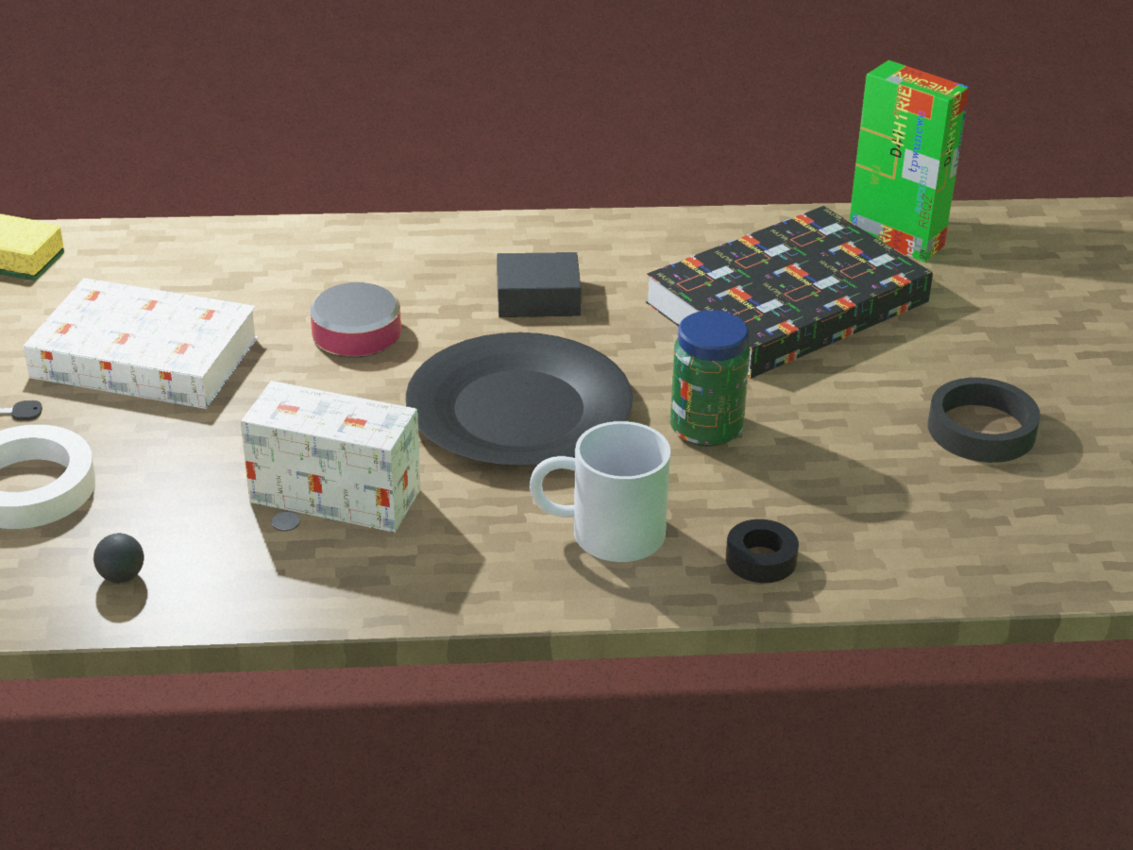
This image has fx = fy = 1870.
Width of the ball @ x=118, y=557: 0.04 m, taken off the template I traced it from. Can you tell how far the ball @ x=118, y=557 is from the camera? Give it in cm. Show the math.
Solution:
True span = 4.0 cm, as given
Endpoints: (93, 557), (143, 557)
Apparent span = 143 - 93 = 50 px
Depth = focal length * true span / apparent span = 1870 * 4.0 / 50 = 149.6 cm
